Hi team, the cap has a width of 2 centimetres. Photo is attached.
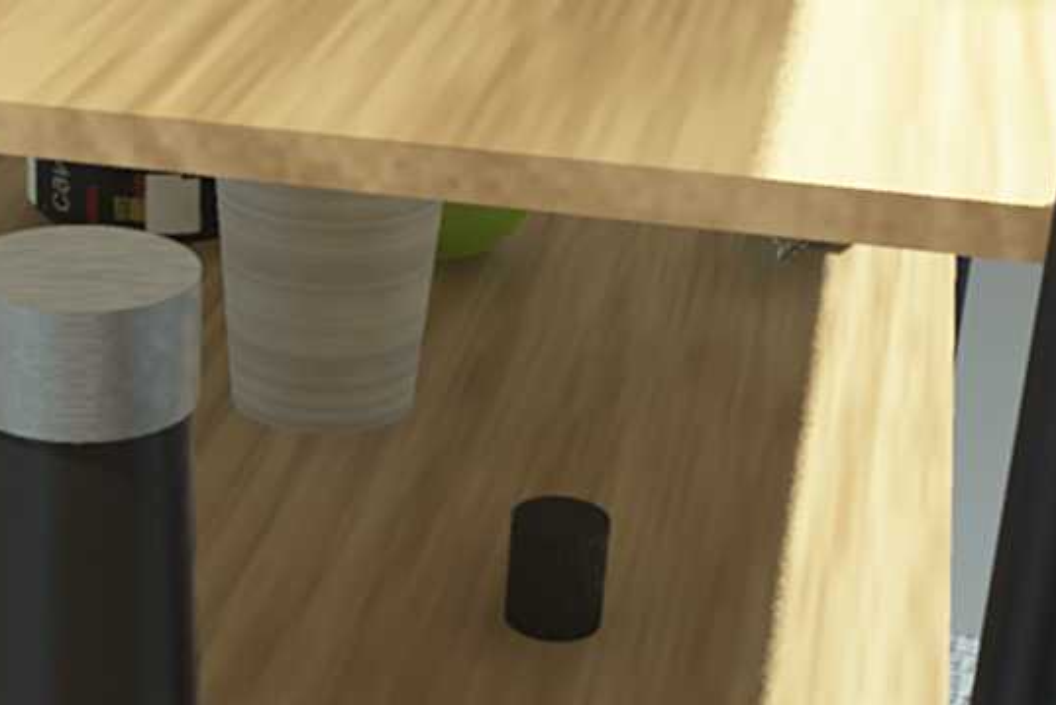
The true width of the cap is 2 centimetres.
